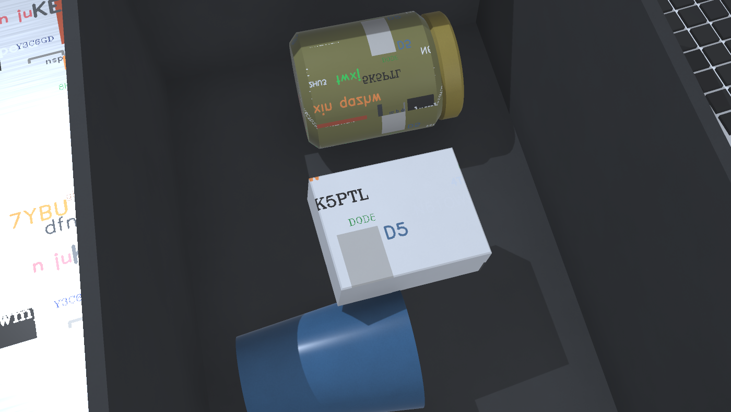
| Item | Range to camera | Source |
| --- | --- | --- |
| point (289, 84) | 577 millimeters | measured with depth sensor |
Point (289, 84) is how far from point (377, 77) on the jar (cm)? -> 10.7
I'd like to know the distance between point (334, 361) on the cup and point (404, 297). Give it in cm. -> 9.9
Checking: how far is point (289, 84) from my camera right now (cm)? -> 57.7
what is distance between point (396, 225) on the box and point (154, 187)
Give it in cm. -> 13.9
